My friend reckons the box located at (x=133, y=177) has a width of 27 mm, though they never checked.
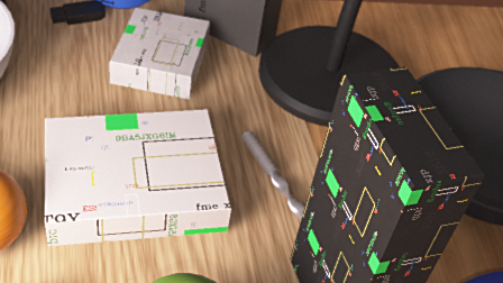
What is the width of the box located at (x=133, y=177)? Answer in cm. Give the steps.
Depth ≈ 53.3 cm
Edge pixels: (45, 182), (221, 172)
Apparent span = √((221 − 45)² + (182 − 172)²) = 176 px
Focal length ≈ 710 px
Real span = depth × apparent span ÷ focal length = 53.3 × 176 ÷ 710 = 13.2 cm
